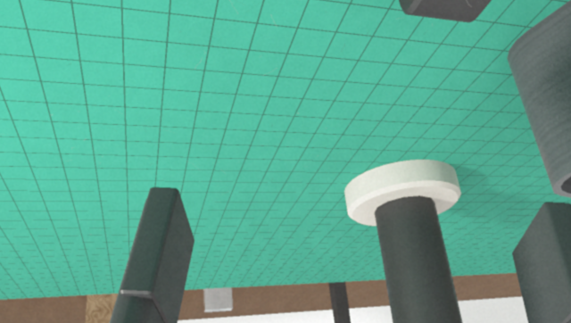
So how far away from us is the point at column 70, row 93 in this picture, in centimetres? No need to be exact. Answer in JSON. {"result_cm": 26}
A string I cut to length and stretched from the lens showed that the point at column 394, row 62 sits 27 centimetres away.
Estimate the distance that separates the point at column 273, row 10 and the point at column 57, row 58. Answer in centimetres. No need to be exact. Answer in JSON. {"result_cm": 10}
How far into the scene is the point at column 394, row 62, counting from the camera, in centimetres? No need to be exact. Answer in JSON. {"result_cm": 27}
